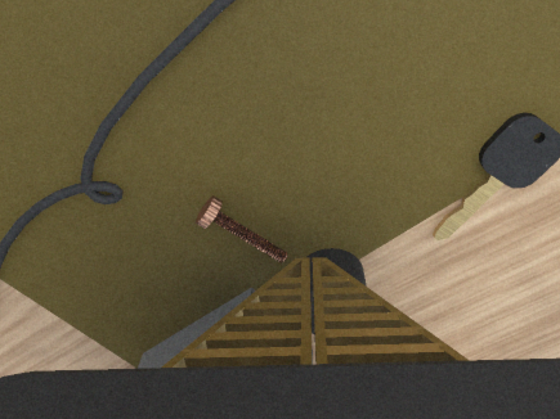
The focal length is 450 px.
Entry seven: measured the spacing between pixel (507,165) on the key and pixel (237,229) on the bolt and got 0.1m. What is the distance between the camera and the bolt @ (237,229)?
0.167m.
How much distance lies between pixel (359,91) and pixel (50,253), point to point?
Straight line: 0.138m.
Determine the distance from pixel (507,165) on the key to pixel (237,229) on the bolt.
I get 0.1m.
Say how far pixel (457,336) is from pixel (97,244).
0.164m
